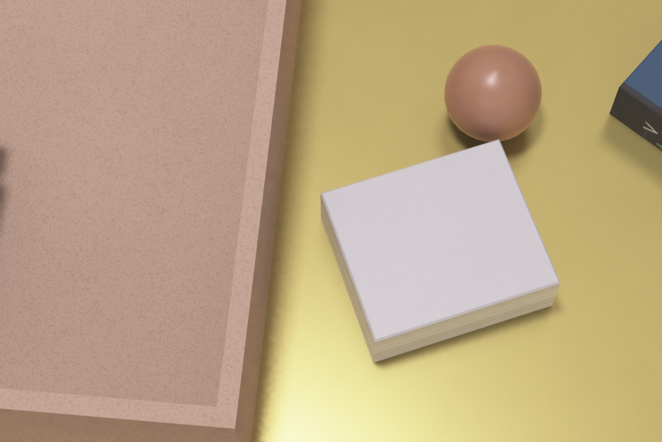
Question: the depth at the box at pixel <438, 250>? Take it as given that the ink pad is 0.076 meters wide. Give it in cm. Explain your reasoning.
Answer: Real size ≈ 8.3 cm
Edges: (343, 279), (532, 218)
Size in the image = √((532 - 343)² + (279 - 218)²) = 199 px
Focal length ≈ 1430 px
Distance = focal length · real size / size in the image = 1430 · 8.3 / 199 = 59.6 cm
